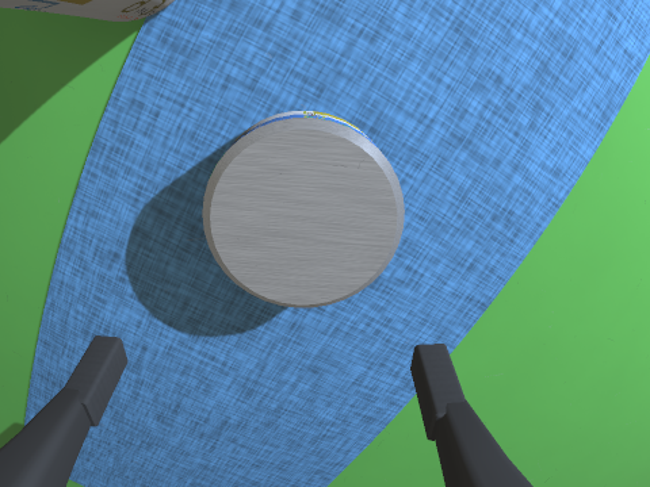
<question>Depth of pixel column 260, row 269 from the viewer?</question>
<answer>187 millimetres</answer>
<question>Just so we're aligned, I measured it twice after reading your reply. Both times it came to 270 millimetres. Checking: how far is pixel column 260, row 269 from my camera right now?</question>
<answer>270 millimetres</answer>
